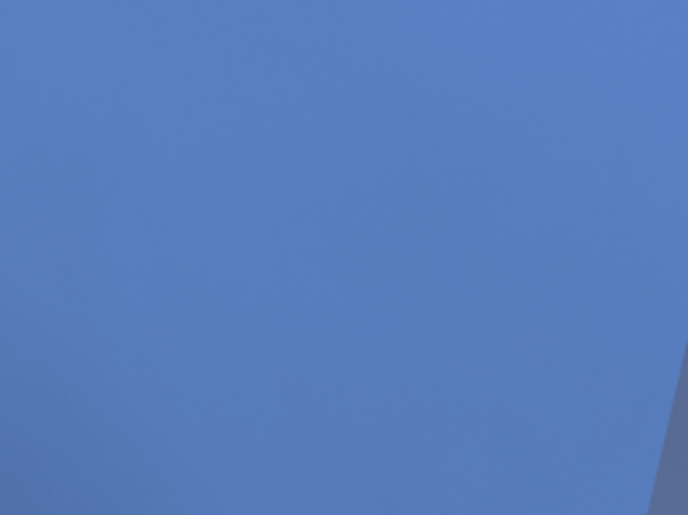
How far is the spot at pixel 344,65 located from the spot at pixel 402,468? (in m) 0.049 metres
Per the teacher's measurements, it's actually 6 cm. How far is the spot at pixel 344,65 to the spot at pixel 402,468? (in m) 0.06 metres
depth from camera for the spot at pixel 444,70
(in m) 0.419 metres
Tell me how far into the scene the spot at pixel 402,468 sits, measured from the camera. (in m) 0.462 metres
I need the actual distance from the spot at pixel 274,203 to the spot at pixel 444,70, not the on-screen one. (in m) 0.041 metres
